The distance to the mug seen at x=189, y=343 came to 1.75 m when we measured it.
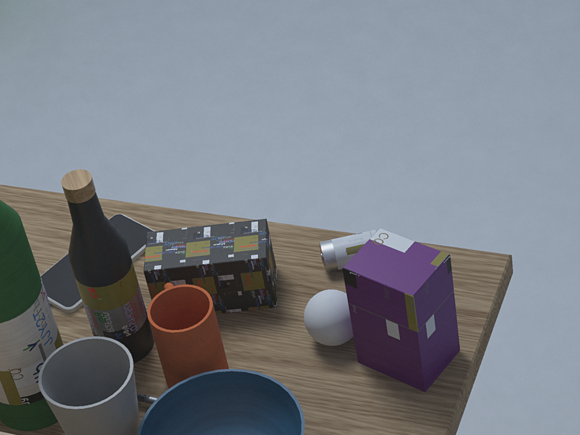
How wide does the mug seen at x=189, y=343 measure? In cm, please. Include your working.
Depth ≈ 175.0 cm (your figure)
Edges: (154, 339), (217, 321)
Size in pixels = √((217 − 154)² + (339 − 321)²) = 66 px
Focal length ≈ 1610 px
Actual size = depth × size in pixels ÷ focal length = 175.0 × 66 ÷ 1610 = 7.2 cm
